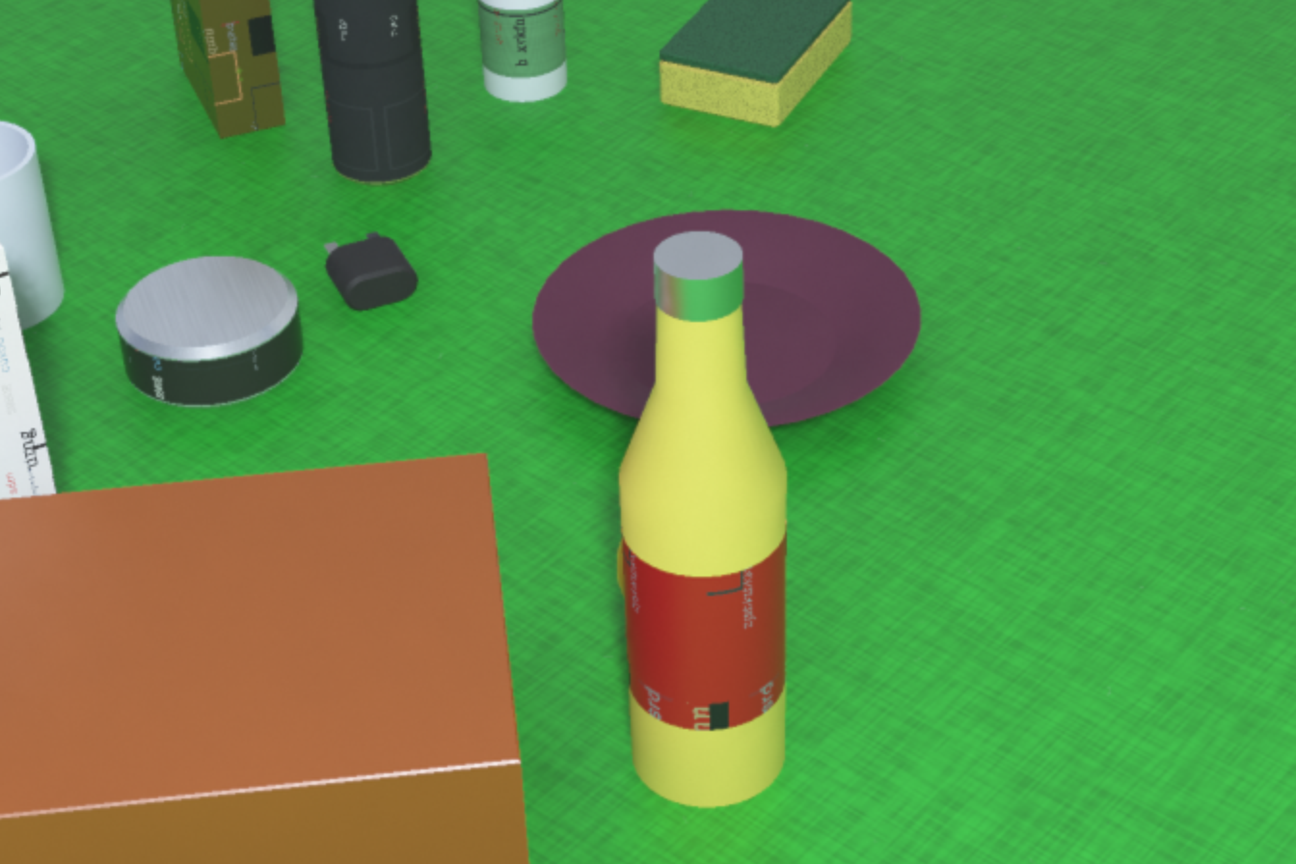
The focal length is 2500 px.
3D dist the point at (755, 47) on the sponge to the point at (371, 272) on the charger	0.28m
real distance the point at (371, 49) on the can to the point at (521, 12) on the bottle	0.12m
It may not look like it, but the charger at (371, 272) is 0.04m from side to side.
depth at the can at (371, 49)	1.35m
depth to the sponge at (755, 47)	1.46m
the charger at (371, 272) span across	0.04m
